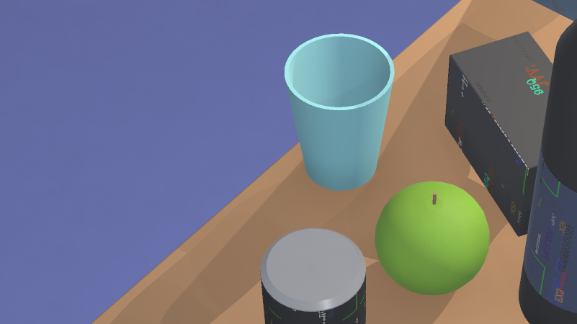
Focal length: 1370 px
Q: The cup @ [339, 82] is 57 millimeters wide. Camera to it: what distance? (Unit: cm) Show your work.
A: Actual span: about 5.7 cm (your figure)
Opposite edges: (290, 102), (385, 120)
Span in the image = sqrt((385 - 290)^2 + (120 - 102)^2) = 97 px
Distance from the camera = focal length * actual span / span in the image = 1370 * 5.7 / 97 = 80.5 cm
